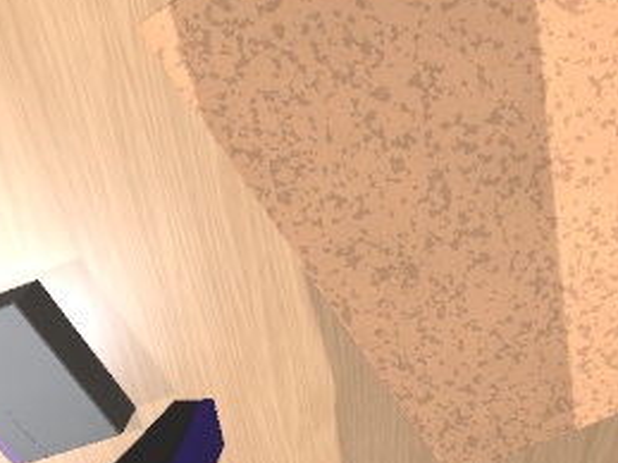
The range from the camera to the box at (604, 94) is 18.1 cm.
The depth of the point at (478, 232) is 20.1 cm.
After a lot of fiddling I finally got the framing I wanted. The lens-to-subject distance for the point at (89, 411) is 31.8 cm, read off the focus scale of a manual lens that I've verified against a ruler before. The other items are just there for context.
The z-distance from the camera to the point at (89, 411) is 31.8 cm.
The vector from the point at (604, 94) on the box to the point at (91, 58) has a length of 18.4 cm.
